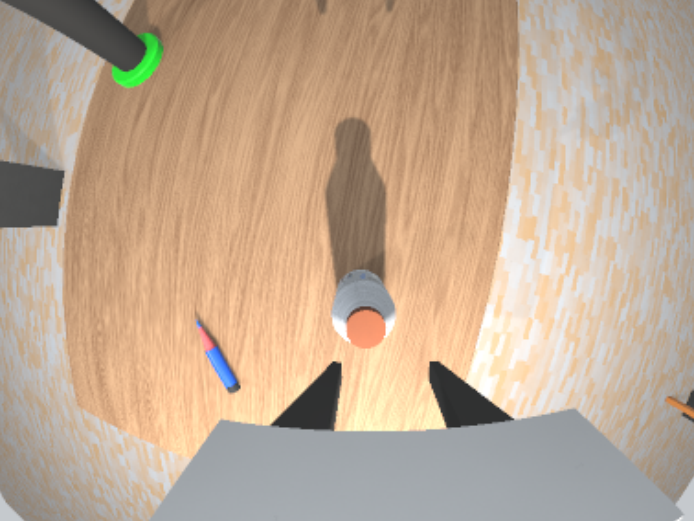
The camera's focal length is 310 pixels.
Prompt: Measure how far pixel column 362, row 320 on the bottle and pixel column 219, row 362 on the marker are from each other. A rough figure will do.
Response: 23 cm

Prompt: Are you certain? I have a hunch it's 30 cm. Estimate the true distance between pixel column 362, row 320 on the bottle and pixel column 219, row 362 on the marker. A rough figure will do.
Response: 23 cm

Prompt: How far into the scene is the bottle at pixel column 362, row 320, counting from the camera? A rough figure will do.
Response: 22 cm

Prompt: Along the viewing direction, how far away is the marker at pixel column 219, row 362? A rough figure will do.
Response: 36 cm

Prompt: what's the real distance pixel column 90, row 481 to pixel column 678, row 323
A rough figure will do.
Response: 401 cm

